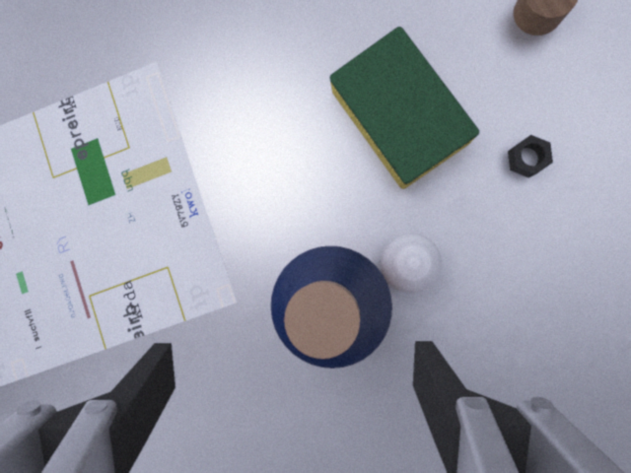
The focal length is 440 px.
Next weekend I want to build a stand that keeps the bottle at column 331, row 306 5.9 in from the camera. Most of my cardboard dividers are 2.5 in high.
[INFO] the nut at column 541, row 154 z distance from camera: 12.6 in
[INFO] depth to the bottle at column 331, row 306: 6.8 in
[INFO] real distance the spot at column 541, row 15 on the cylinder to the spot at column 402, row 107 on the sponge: 4.6 in
